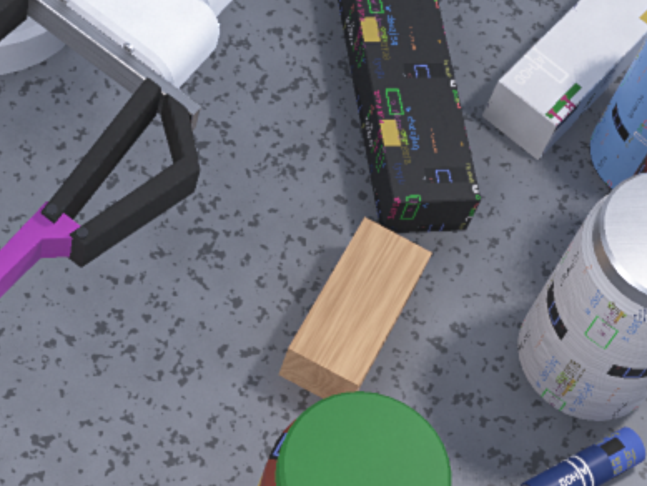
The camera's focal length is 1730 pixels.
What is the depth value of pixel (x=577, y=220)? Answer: around 100 cm
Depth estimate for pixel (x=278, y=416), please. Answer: around 90.4 cm
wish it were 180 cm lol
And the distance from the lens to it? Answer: around 90.4 cm
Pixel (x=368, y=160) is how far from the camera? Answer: around 99 cm
